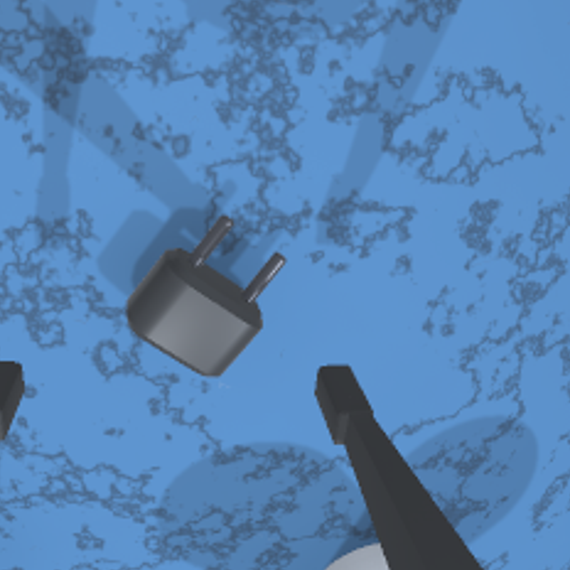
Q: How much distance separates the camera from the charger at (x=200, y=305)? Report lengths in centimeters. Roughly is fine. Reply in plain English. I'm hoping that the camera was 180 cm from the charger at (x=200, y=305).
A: The depth of the charger at (x=200, y=305) is 15 cm.
